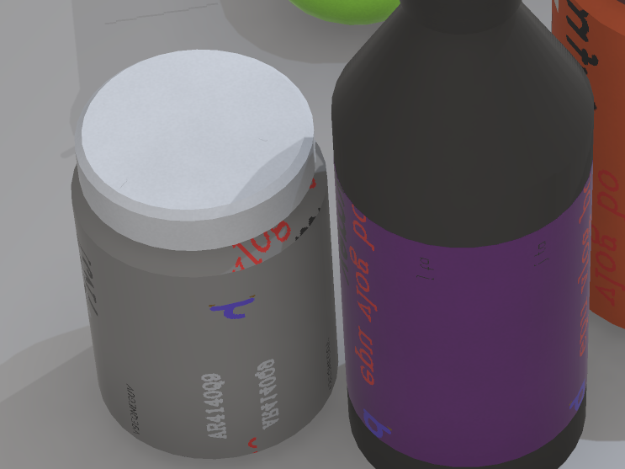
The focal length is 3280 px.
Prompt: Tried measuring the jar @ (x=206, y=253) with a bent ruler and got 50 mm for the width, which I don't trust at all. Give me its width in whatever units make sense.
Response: 65 mm

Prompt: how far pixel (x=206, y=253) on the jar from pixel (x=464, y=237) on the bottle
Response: 70 mm

